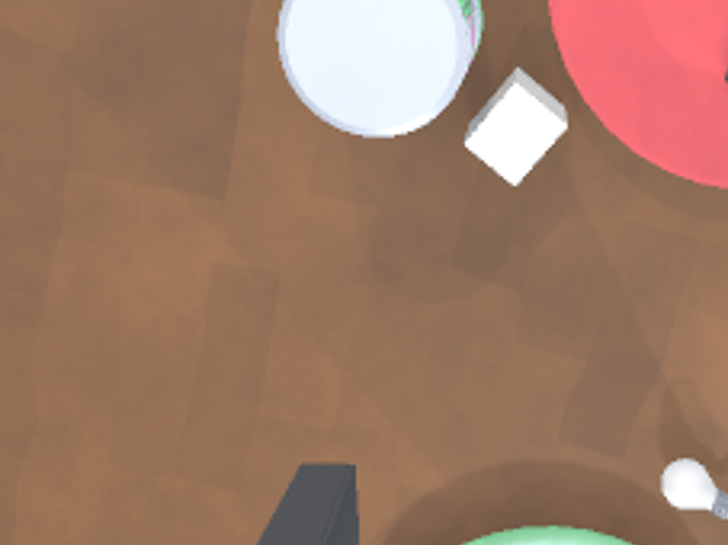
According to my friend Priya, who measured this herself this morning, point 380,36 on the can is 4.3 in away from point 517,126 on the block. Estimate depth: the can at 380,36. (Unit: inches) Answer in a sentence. Seen from the camera, the can at 380,36 lies at a depth of 16.7 in.
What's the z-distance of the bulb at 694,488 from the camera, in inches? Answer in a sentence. The z-distance from the camera to the bulb at 694,488 is 23.1 in.
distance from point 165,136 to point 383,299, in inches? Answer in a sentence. Going straight from point 165,136 to point 383,299 covers 6.5 in.
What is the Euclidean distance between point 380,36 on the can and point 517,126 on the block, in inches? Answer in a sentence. The straight-line distance between point 380,36 on the can and point 517,126 on the block is 4.3 in.
